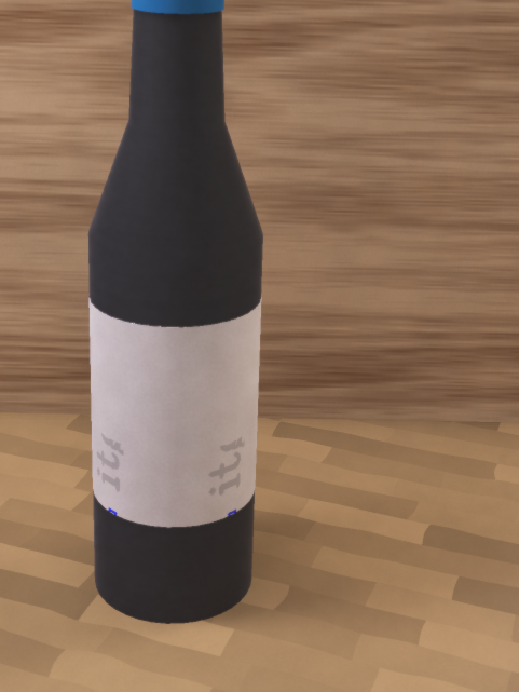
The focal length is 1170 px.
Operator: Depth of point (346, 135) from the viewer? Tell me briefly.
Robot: Its depth is about 0.524 m.
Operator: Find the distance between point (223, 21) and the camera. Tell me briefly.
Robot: The depth is 0.503 m.
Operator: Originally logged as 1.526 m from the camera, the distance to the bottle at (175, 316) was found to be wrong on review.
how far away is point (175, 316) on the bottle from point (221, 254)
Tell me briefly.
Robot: They're about 0.025 m apart.
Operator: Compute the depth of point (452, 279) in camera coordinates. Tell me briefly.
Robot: The camera is 0.552 m from point (452, 279).
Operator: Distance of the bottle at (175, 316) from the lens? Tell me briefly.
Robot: Somewhere near 0.382 m.
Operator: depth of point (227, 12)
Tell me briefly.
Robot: 0.501 m from the camera.
